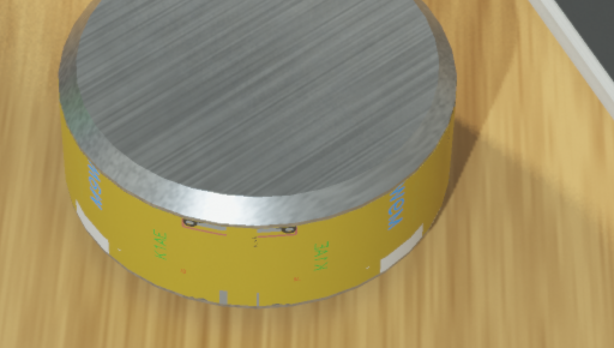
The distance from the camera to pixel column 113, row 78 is 52.9 centimeters.
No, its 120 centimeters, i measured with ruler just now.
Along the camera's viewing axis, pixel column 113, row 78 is 120 centimeters out.
